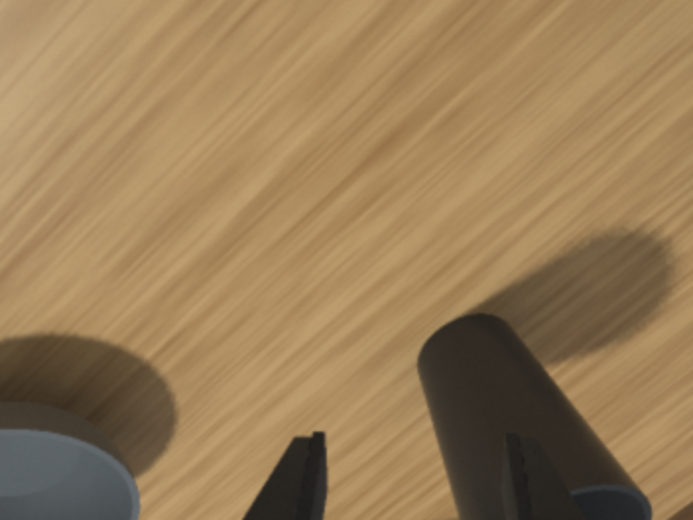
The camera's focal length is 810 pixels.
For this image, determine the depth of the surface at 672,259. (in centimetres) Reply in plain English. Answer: The depth is 39.1 centimetres.
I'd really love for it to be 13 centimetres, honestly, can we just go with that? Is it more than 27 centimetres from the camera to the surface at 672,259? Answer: Yes
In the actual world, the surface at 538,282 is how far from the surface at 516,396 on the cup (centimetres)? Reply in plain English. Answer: About 7.1 centimetres, straight-line.
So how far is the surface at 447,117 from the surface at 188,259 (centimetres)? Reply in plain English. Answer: It comes to 11.7 centimetres.
